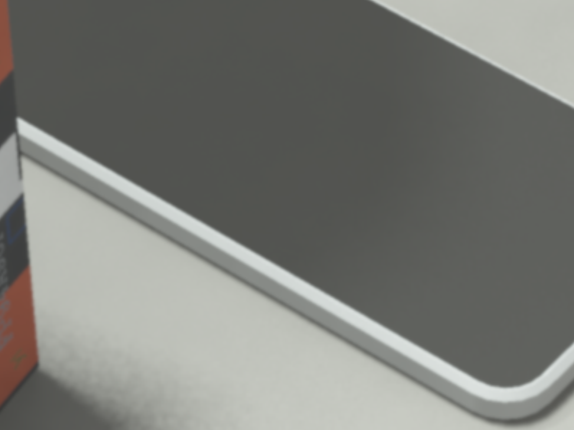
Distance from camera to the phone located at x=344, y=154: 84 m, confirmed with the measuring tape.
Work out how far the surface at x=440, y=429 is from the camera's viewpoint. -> 80cm
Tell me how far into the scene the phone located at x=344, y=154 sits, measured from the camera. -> 84 m can't be right. It looks like about 84cm.
